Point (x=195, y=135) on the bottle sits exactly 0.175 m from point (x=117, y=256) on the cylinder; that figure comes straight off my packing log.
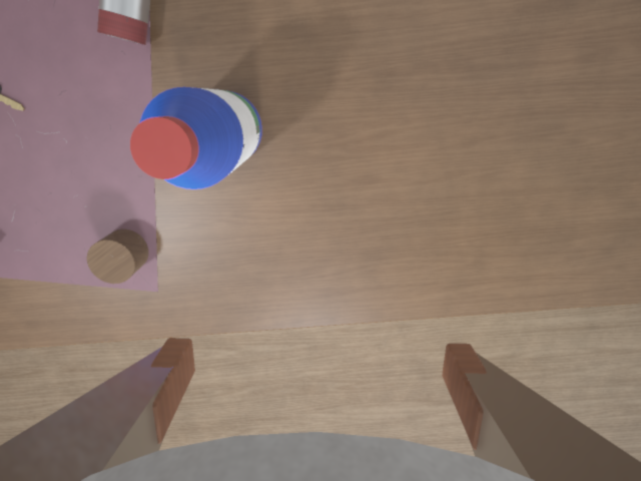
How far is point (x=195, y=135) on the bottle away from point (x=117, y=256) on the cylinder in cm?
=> 17.5 centimetres
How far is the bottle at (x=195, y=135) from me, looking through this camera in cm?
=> 19.7 centimetres
